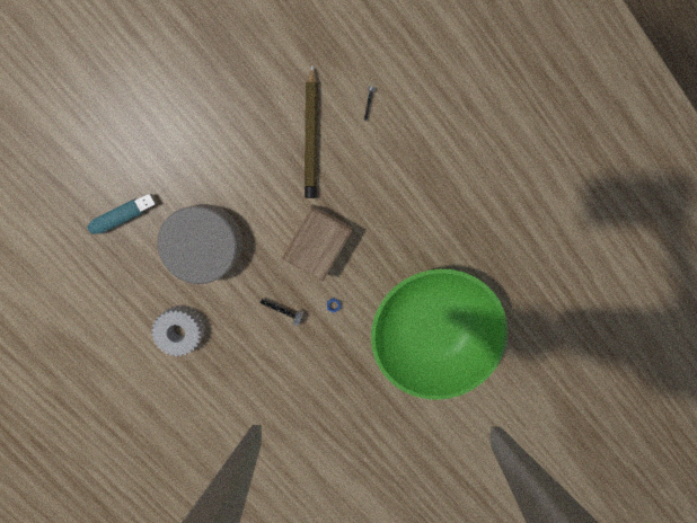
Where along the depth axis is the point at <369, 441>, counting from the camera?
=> approx. 392 millimeters
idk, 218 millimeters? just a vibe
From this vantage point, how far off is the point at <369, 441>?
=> approx. 392 millimeters
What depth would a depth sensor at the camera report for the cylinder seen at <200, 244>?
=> approx. 333 millimeters
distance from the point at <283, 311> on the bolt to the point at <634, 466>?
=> approx. 319 millimeters
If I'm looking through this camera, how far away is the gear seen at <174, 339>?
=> approx. 359 millimeters
